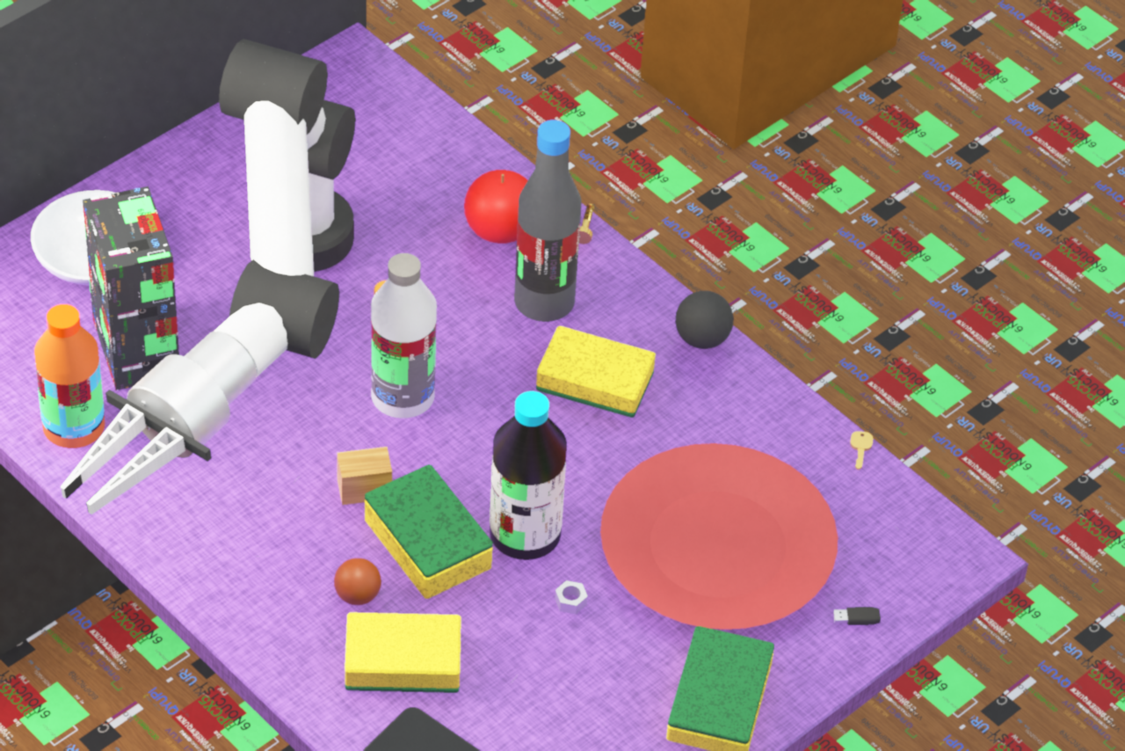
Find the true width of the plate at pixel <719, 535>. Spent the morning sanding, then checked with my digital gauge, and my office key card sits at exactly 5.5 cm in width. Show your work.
Depth ~ 316.7 cm
Opposite edges: (601, 526), (837, 546)
Size in the image = sqrt((837 - 601)**2 + (546 - 526)**2) = 237 px
Focal length ~ 3440 px
True size = depth * size in the image / focal length = 316.7 * 237 / 3440 = 21.8 cm
